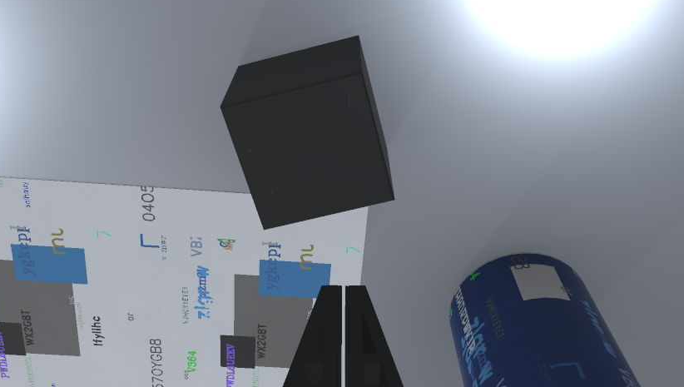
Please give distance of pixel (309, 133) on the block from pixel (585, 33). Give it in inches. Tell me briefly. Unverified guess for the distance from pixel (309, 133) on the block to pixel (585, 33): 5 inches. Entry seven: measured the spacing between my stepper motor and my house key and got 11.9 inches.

Just about 3.9 inches.

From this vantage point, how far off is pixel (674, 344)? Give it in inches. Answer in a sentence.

I'd say 11.2 inches.

